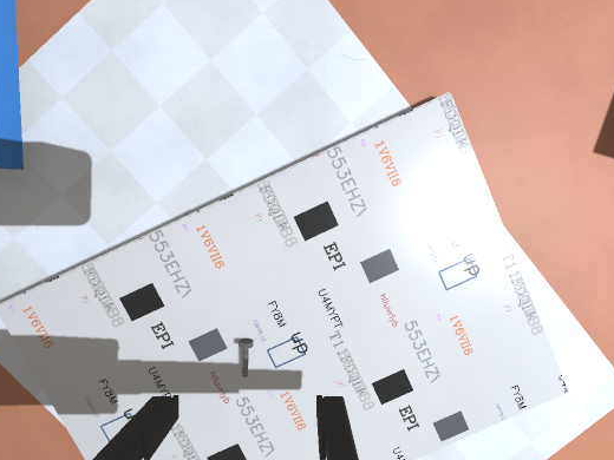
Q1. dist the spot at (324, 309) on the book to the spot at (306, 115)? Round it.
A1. 4 inches

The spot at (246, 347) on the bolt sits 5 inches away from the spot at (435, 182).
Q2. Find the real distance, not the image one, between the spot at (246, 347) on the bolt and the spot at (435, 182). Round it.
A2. 5 inches

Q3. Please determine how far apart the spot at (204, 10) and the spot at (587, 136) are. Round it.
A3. 8 inches

